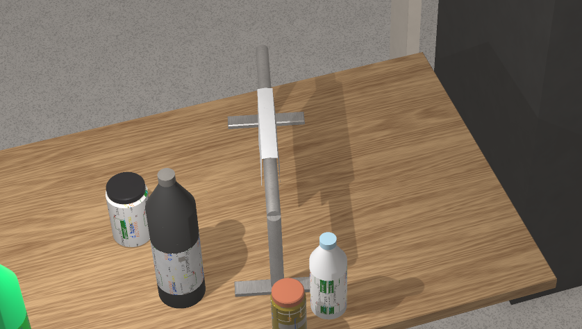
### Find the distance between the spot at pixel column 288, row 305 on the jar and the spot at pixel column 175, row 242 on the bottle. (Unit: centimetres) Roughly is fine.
23cm

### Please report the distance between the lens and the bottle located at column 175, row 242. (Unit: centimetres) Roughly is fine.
232cm

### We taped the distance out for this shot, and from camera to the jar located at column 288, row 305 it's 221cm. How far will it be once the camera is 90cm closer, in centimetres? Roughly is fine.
131cm

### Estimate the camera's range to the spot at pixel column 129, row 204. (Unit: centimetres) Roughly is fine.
238cm

